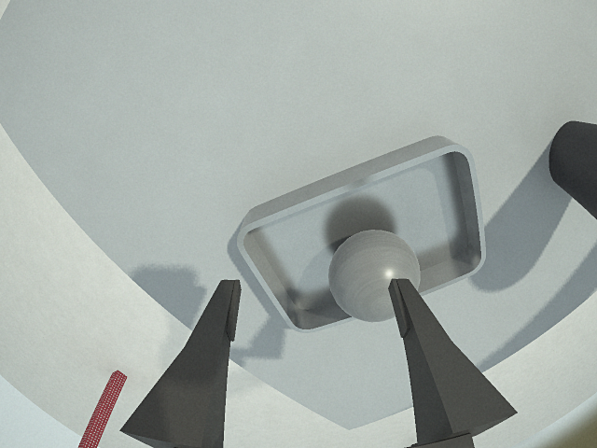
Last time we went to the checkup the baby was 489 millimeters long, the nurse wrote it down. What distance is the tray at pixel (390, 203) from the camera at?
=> 192 millimeters.
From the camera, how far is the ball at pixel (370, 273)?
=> 156 millimeters.
